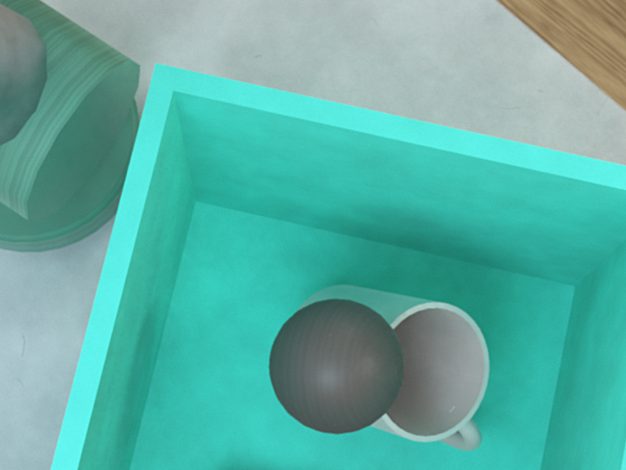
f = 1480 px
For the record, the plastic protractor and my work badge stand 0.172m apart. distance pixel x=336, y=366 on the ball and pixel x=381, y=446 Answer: roughly 0.194m
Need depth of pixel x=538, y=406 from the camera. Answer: roughly 0.89m
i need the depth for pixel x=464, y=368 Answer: roughly 0.812m
